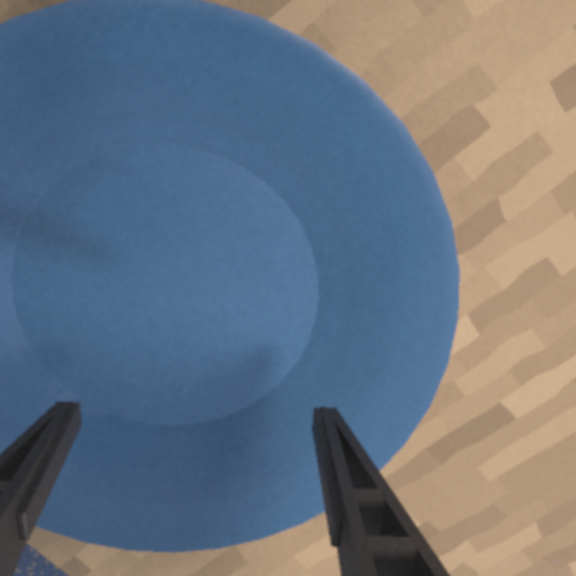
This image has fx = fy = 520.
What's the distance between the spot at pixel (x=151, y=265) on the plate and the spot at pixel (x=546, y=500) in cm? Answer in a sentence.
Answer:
The distance from the spot at pixel (x=151, y=265) on the plate to the spot at pixel (x=546, y=500) is 16 cm.
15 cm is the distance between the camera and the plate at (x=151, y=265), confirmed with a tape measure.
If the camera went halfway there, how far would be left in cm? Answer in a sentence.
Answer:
It works out to 7.5 cm.
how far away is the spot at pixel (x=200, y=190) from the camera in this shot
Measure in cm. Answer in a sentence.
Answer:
The depth of the spot at pixel (x=200, y=190) is 14.2 cm.
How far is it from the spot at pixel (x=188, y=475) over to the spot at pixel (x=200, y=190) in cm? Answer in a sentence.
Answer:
The 3D distance between the spot at pixel (x=188, y=475) and the spot at pixel (x=200, y=190) comes to 9.2 cm.
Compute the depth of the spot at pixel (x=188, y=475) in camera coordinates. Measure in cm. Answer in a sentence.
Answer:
Measured from the camera, the spot at pixel (x=188, y=475) is 17.3 cm away.
